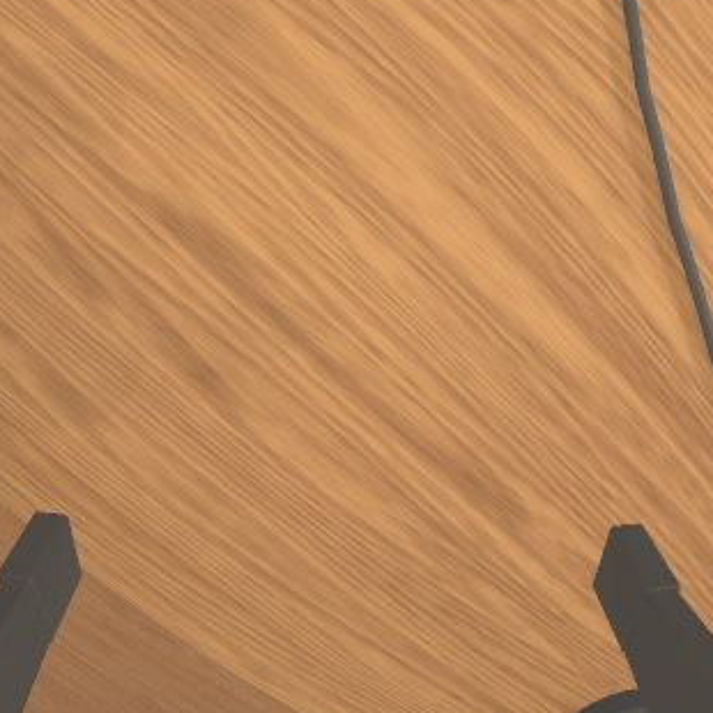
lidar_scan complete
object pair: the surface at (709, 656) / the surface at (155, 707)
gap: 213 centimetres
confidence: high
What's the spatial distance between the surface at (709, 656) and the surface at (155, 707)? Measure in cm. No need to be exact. 213 centimetres
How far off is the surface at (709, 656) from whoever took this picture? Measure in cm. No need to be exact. 10 centimetres
